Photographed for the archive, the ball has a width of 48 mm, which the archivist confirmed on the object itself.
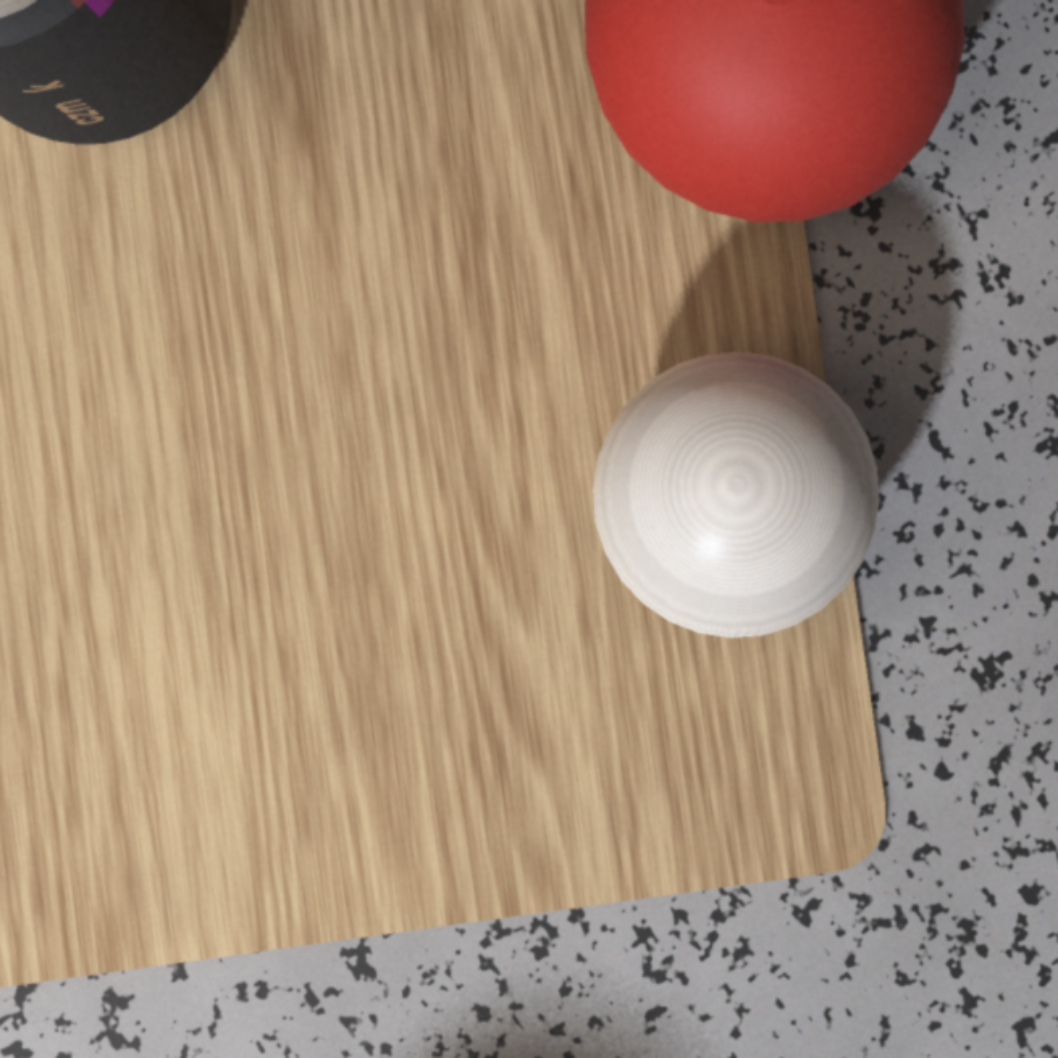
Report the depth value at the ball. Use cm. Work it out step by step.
Physical size ~ 4.8 cm (as stated)
Edge pixels: (635, 595), (836, 394)
Apparent size = sqrt((836 - 635)**2 + (595 - 394)**2) = 284 px
Focal length ~ 2110 px
Distance = focal length * physical size / apparent size = 2110 * 4.8 / 284 = 35.7 cm
